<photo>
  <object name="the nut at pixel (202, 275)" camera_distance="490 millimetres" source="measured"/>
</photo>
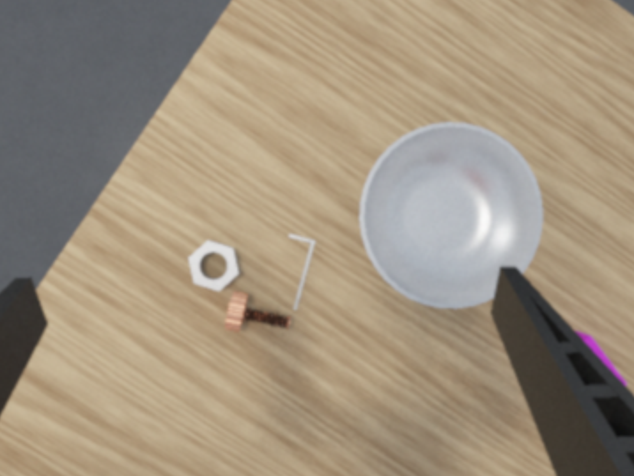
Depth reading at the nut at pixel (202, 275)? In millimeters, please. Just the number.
490

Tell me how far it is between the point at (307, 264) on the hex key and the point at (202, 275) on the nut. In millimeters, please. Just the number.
96

